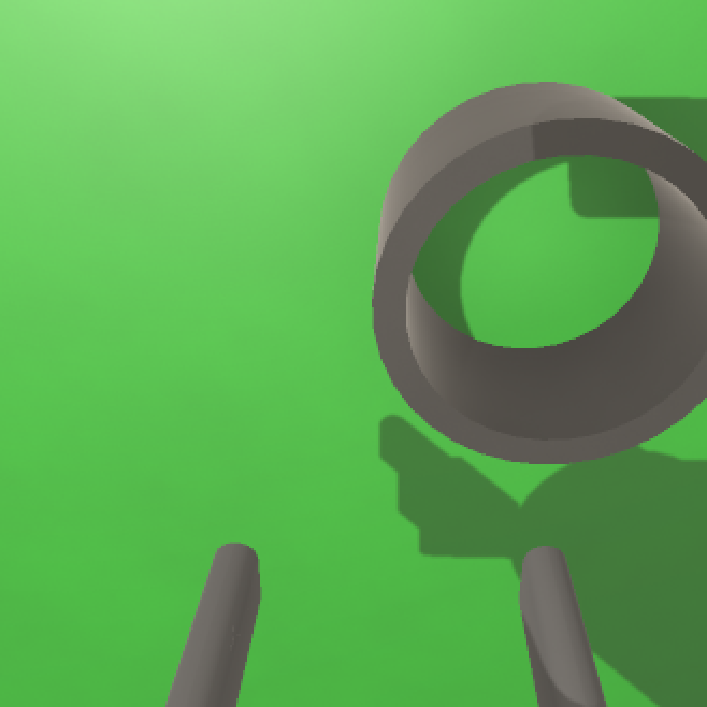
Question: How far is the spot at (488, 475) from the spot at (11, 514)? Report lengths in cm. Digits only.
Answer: 17

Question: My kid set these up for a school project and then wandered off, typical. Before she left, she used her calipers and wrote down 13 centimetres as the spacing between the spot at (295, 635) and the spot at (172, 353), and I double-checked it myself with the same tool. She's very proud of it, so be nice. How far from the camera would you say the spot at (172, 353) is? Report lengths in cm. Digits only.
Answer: 23

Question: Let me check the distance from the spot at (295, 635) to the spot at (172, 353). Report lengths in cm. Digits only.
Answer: 13

